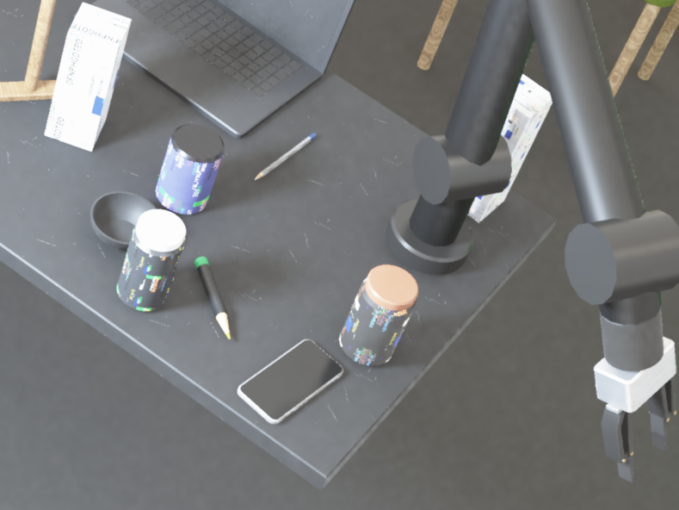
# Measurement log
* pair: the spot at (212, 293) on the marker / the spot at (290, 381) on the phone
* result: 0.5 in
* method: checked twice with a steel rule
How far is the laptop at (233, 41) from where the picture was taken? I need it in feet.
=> 9.1 ft
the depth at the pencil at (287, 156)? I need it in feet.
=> 8.7 ft
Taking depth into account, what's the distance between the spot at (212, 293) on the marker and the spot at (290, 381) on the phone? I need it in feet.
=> That 0.5 in doesn't fit this picture. I'd estimate 0.5 ft.
